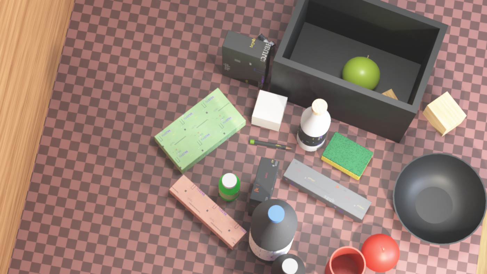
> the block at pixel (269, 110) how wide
Roughly 0.06 m.
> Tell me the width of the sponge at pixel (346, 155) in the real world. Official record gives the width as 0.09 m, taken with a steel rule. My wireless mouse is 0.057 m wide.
0.09 m wide.
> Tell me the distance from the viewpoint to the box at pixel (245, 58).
It's 2.11 m away.
